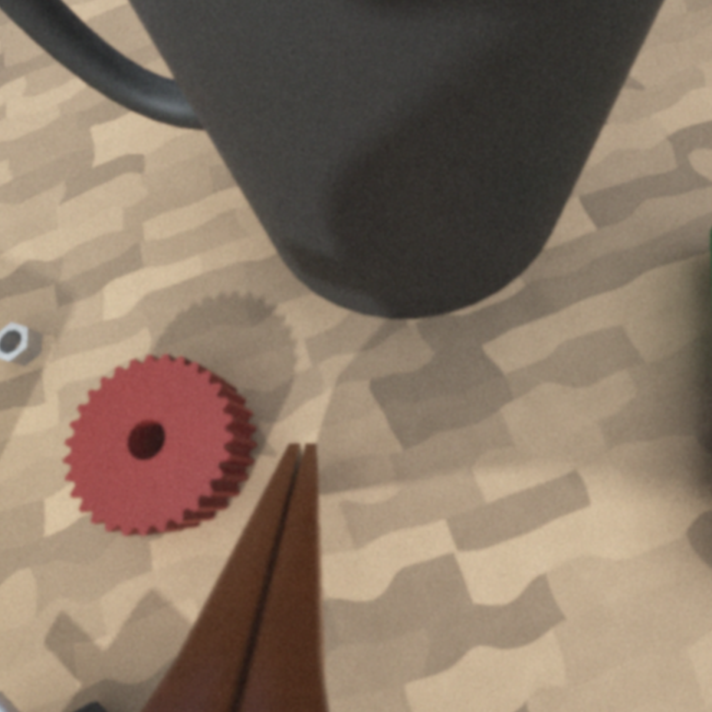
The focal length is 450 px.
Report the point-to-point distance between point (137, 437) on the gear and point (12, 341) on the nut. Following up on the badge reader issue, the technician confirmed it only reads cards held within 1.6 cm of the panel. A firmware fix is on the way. 5.6 cm
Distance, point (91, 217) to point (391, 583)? 12.8 cm
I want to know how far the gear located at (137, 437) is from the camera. 9.7 cm
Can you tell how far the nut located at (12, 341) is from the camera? 12.1 cm
